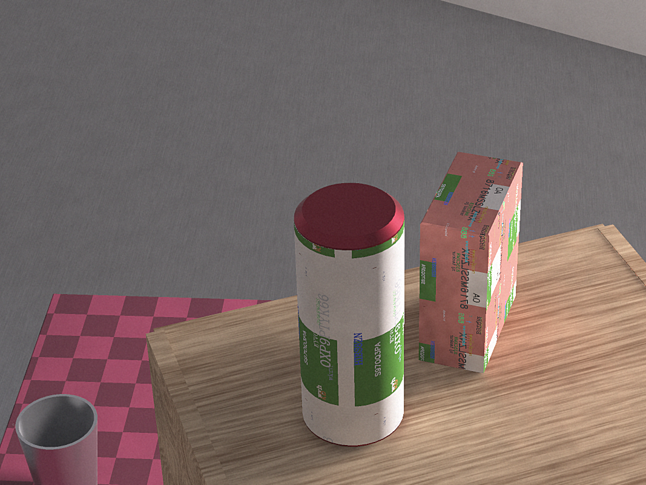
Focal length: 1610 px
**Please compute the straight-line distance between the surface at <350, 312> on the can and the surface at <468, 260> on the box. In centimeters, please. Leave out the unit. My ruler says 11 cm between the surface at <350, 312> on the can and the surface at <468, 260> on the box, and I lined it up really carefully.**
11

